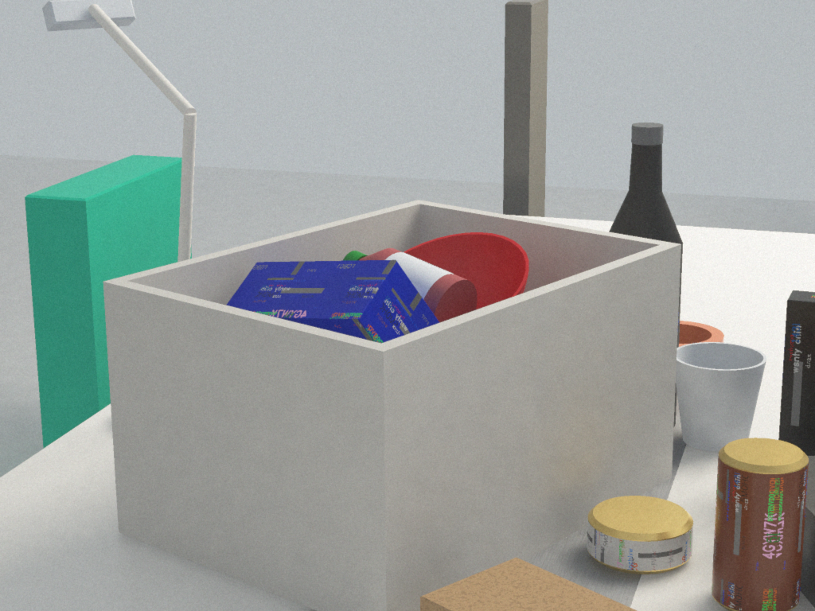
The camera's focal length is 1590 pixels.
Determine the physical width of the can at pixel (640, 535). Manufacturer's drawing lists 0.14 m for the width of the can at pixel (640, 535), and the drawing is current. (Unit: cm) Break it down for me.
Actual size = 14.0 cm (as stated)
There's nothing to calculate: the width is 14.0 cm.
